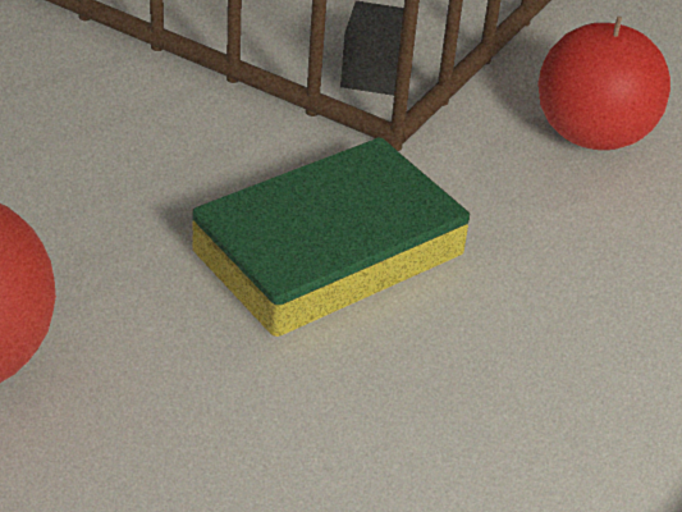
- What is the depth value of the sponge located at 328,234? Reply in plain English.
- Looks like 61.3 cm.
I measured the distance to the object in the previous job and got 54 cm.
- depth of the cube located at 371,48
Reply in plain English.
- 72.4 cm, roughly.
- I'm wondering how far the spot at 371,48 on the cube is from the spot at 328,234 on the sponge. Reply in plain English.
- Looks like 15 cm.
